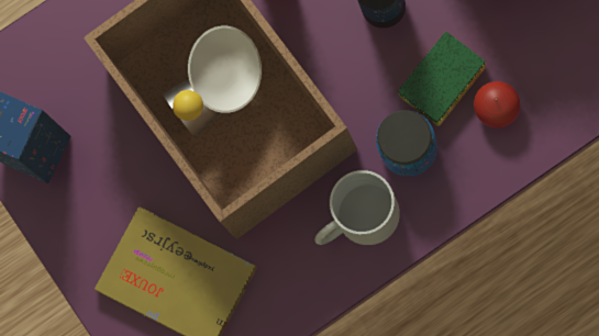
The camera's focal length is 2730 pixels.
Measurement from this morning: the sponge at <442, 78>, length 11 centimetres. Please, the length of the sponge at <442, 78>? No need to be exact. 11 centimetres
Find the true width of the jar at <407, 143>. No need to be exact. around 8 centimetres
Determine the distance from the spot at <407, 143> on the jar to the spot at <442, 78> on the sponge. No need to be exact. around 12 centimetres
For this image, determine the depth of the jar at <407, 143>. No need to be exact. around 365 centimetres
